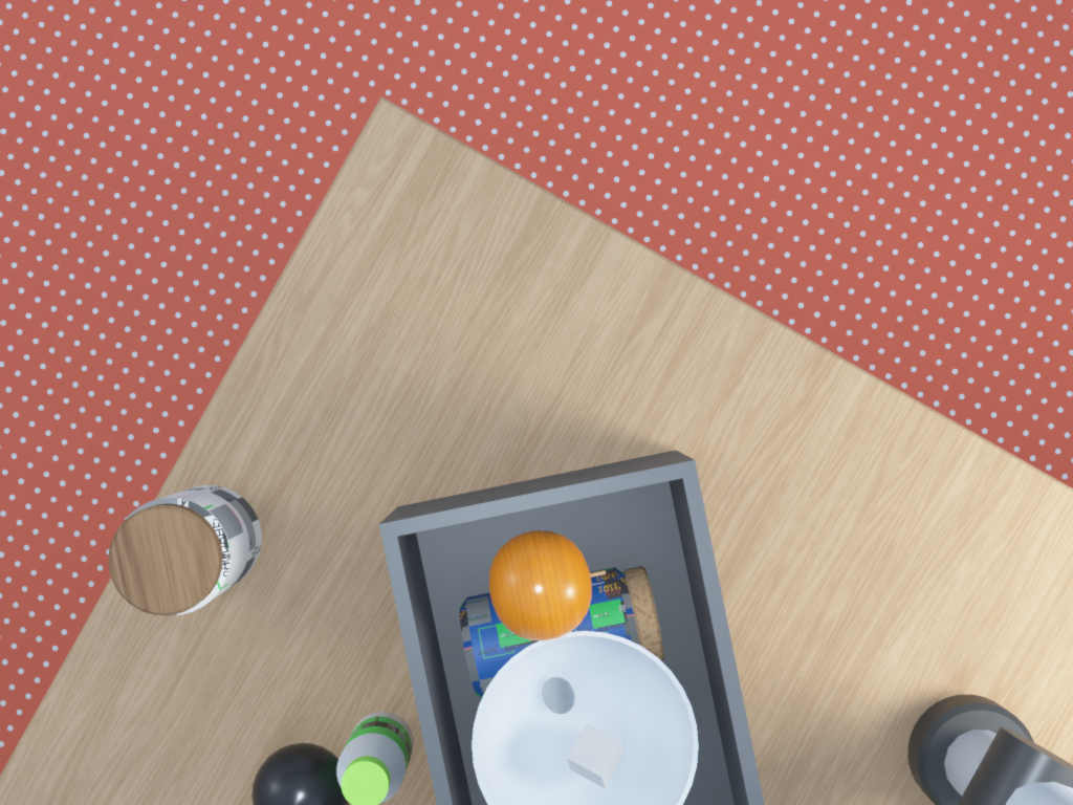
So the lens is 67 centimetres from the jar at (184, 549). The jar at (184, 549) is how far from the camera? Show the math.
Distance = 67.0 cm (from the question)
There's nothing to calculate: the depth is 67.0 cm.
